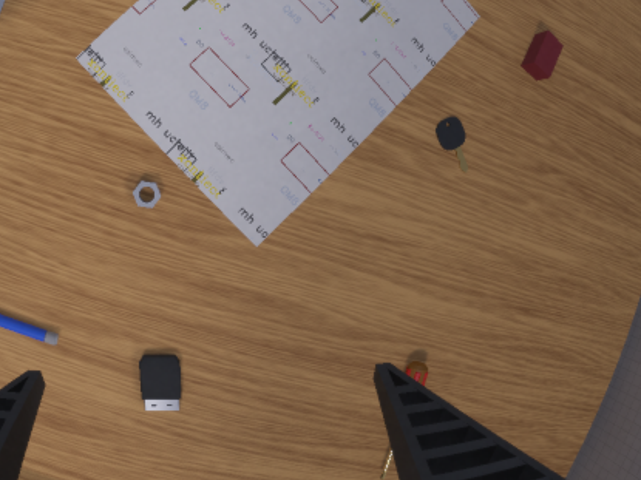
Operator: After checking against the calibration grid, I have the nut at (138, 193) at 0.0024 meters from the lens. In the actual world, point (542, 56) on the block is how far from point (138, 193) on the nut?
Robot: 0.386 meters
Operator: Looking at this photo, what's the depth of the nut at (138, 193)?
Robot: I think there's been a mix-up: it looks like 0.36 meters, not 0.0024 meters.
